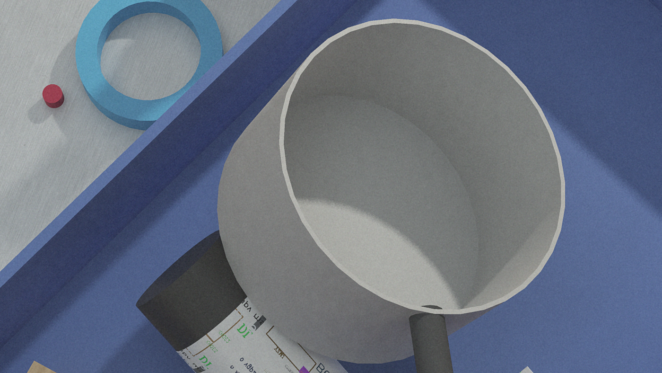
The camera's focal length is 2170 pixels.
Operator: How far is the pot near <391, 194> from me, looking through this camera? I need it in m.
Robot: approx. 1.48 m
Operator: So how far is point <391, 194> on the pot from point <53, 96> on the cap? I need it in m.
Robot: approx. 0.27 m
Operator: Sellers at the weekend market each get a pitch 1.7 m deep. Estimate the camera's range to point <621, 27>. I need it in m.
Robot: approx. 1.6 m
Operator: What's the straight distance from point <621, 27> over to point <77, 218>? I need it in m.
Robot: approx. 0.43 m
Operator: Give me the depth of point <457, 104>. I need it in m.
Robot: approx. 1.47 m
